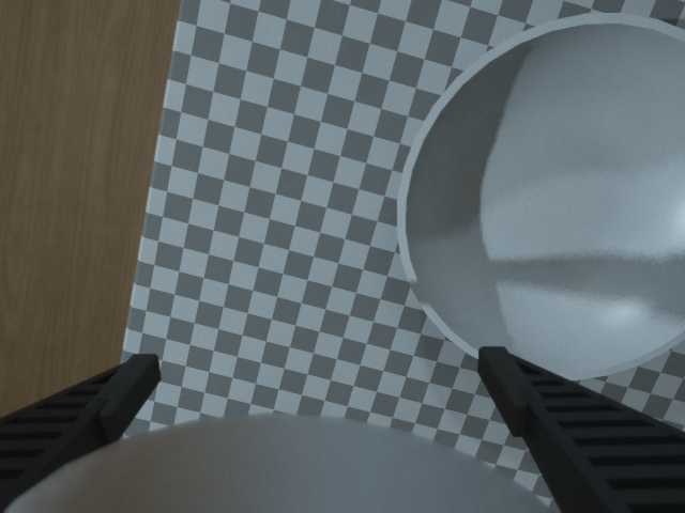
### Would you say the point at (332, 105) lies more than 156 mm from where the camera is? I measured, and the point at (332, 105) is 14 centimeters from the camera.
no

